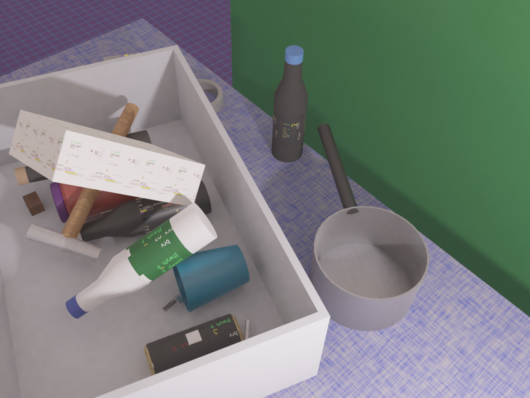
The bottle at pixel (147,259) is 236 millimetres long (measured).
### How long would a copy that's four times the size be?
944 millimetres

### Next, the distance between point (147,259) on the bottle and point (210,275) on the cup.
98 millimetres

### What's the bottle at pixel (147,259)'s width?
58 millimetres

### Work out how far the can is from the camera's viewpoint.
777 millimetres

